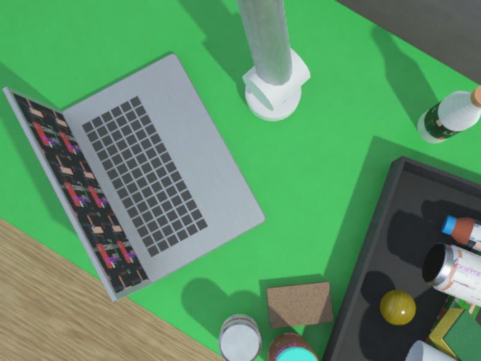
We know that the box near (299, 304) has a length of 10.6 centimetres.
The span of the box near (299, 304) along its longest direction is 10.6 centimetres.
